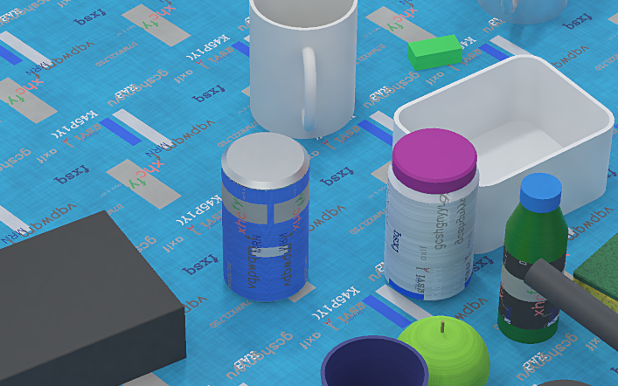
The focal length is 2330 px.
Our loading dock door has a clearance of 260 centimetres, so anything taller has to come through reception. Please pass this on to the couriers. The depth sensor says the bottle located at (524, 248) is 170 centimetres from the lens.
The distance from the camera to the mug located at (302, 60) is 189 centimetres.
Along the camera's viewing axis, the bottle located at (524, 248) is 170 centimetres out.
